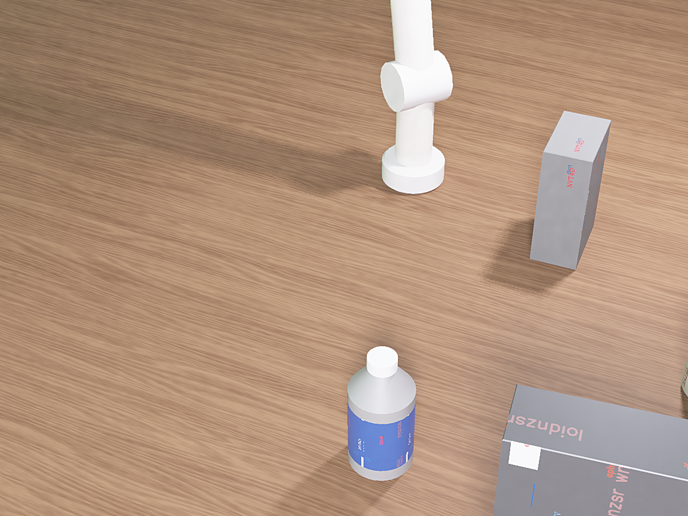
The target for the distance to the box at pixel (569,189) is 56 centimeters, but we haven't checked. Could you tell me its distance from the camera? approx. 131.5 centimeters
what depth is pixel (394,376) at approx. 106.4 centimeters
